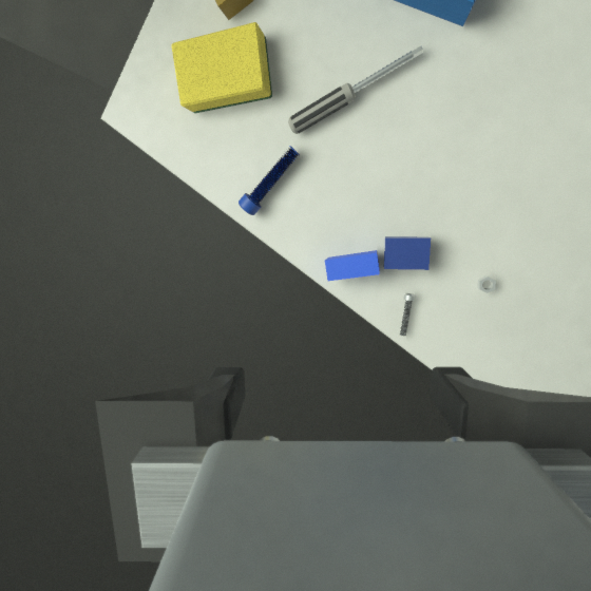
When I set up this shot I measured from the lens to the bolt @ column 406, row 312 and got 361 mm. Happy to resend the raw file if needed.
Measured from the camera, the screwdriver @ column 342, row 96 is 326 mm away.
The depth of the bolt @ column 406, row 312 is 361 mm.
